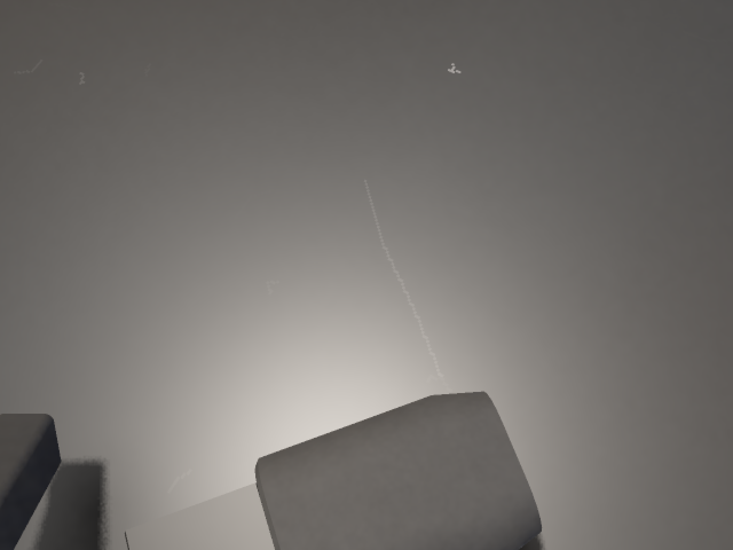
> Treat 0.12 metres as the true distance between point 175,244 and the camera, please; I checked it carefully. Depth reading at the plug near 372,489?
0.09 metres from the camera.
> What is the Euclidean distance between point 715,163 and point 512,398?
I get 0.04 metres.
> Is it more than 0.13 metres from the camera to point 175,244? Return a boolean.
False
